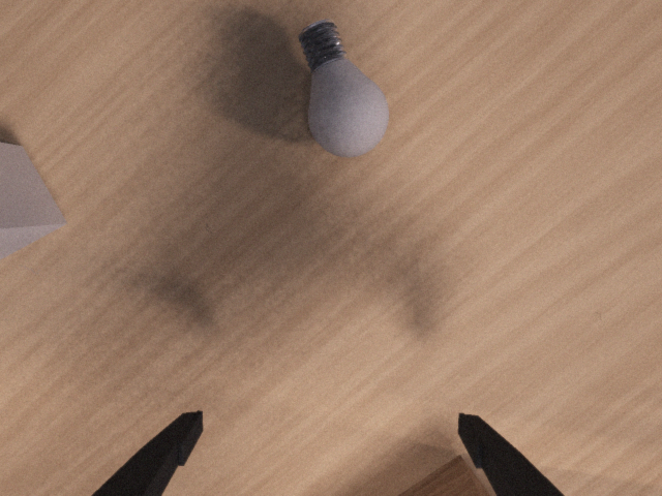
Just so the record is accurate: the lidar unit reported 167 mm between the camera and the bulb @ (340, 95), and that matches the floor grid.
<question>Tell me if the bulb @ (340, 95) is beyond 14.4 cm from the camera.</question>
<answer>yes</answer>
